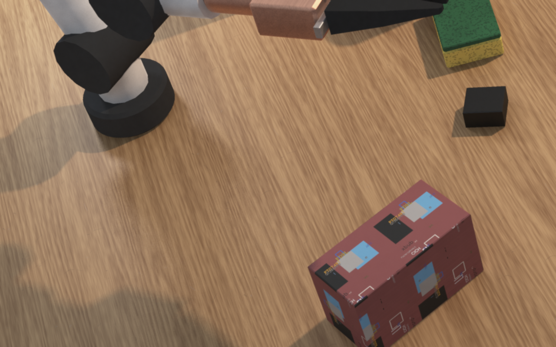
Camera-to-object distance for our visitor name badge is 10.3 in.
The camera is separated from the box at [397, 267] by 45.3 in.
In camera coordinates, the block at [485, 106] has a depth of 52.4 in.
